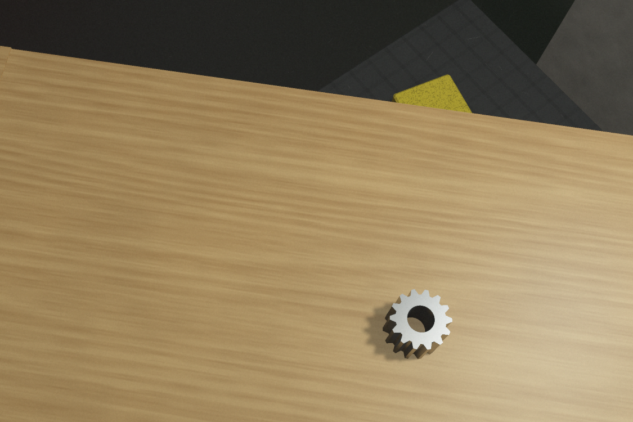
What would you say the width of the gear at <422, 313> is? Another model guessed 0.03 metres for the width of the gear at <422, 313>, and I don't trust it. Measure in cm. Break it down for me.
Distance ≈ 31.7 cm
Edges: (392, 305), (440, 343)
Span in the image = √((440 - 392)² + (343 - 305)²) = 61 px
Focal length ≈ 740 px
Actual span = distance × span in the image / focal length = 31.7 × 61 / 740 = 2.6 cm
